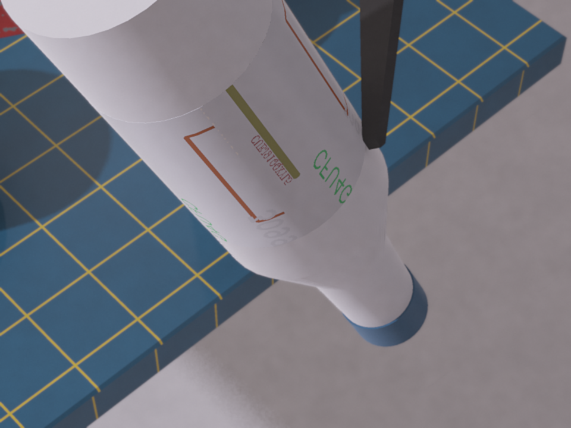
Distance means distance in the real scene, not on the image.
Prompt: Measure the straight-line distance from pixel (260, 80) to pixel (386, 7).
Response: 0.09 meters

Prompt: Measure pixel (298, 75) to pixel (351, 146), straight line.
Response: 0.04 meters

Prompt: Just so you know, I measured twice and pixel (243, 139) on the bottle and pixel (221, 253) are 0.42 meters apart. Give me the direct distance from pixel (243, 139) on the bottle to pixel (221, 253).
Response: 0.42 meters

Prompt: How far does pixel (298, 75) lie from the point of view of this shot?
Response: 0.36 meters

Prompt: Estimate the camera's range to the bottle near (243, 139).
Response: 0.35 meters

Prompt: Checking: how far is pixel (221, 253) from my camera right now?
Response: 0.77 meters

